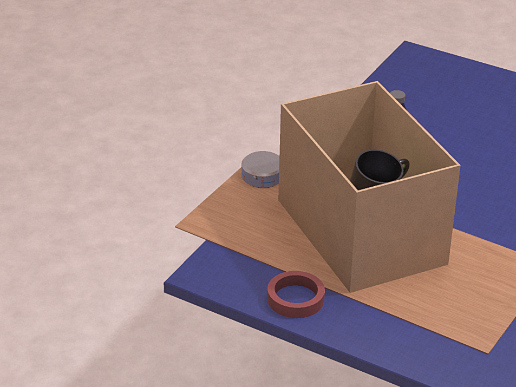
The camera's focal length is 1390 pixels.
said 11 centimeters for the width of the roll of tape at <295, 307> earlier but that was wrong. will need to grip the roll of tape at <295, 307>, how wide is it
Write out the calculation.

Depth ≈ 242.0 cm
Edges: (267, 294), (324, 294)
Apparent span = 324 − 267 = 57 px
True span = depth × apparent span ÷ focal length = 242.0 × 57 ÷ 1390 = 9.9 cm
